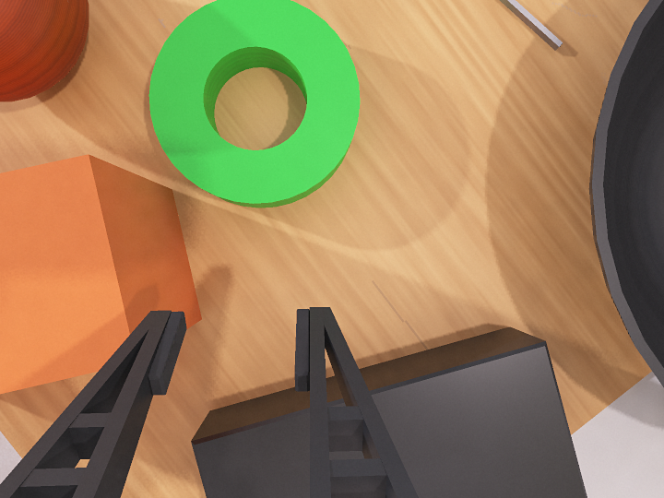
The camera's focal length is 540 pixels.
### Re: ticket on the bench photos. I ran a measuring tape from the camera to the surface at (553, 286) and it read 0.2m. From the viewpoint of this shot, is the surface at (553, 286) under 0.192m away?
no

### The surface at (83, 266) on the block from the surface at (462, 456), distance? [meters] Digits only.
0.122

